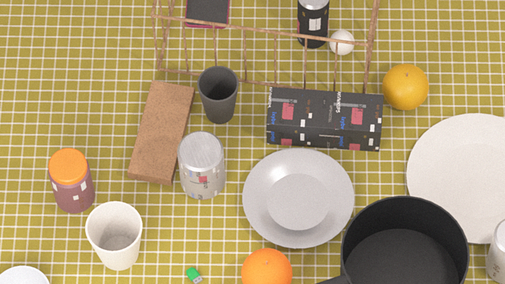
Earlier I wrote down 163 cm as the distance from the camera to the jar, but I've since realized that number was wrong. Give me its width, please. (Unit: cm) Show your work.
Distance from the camera ≈ 266.8 cm
Opposite edges: (51, 185), (91, 175)
Span in the image = sqrt((91 - 51)^2 + (185 - 175)^2) = 41 px
Focal length ≈ 1680 px
Physical span = distance from the camera * span in the image / focal length = 266.8 * 41 / 1680 = 6.5 cm
